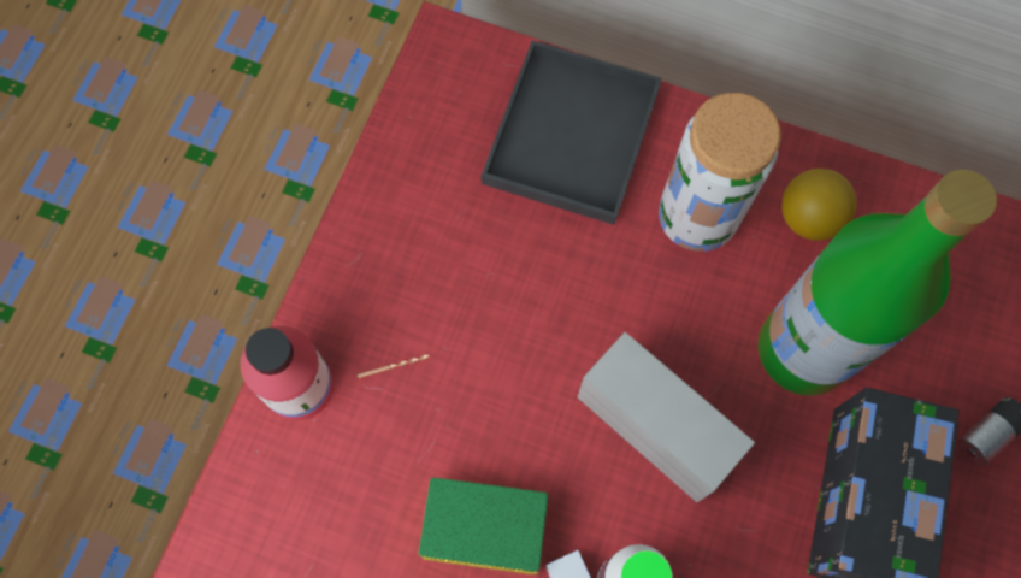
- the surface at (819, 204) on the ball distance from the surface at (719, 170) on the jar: 136 millimetres
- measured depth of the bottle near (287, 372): 714 millimetres
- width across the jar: 62 millimetres
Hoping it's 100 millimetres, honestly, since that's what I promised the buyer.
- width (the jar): 62 millimetres
